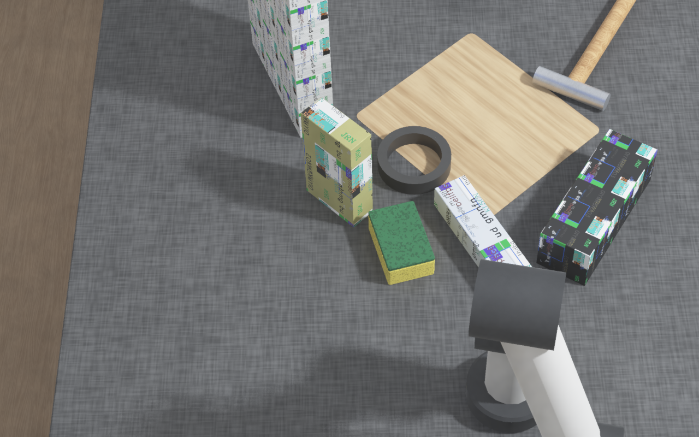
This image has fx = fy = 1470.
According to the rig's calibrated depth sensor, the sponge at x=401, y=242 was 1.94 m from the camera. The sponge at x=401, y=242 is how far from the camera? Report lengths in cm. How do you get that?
Depth = 194.0 cm (your figure)
Answer: 194.0 cm
